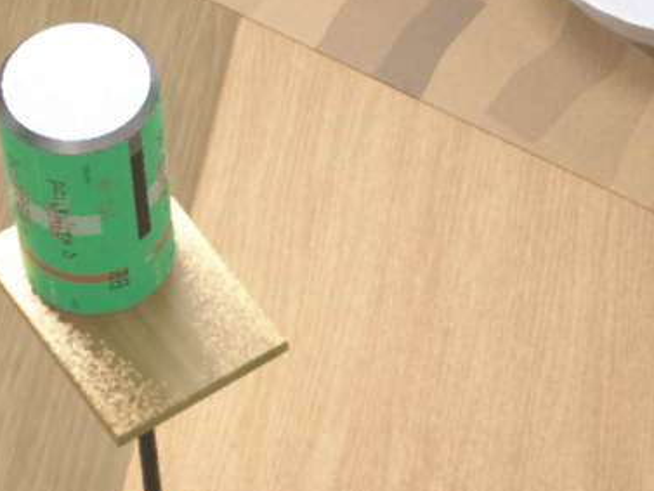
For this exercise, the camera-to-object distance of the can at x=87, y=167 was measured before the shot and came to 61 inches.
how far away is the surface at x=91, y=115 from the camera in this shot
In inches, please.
60.9 inches

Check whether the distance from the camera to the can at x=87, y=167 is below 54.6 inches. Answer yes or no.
no

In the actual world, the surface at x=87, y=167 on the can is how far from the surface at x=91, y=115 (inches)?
1.1 inches

